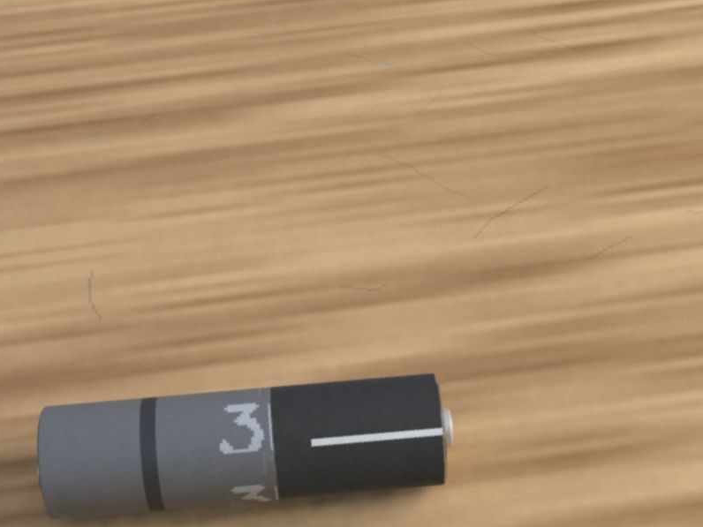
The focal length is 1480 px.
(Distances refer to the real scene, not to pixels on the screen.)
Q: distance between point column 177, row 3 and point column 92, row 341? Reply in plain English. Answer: In the real scene, point column 177, row 3 and point column 92, row 341 are separated by 7.4cm, point to point.
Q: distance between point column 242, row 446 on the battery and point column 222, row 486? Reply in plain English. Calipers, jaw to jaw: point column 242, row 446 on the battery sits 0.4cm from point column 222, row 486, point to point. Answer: Taking depth into account, point column 242, row 446 on the battery and point column 222, row 486 are 0.4cm apart.
